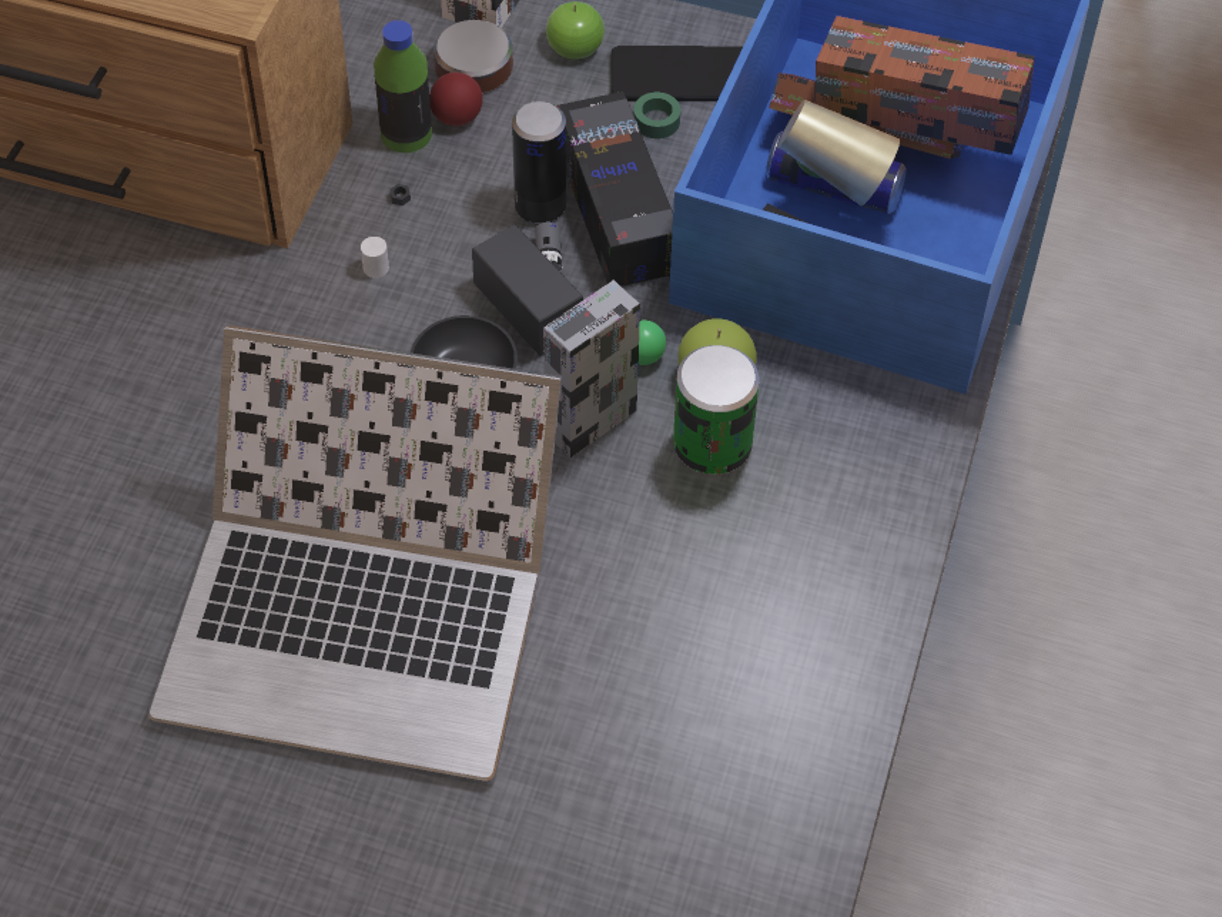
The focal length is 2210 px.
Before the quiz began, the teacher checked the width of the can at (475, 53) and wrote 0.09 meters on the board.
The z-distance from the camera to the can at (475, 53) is 2.39 meters.
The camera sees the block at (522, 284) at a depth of 2.15 meters.
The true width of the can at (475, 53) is 0.09 meters.
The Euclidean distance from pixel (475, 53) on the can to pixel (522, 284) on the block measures 0.34 meters.
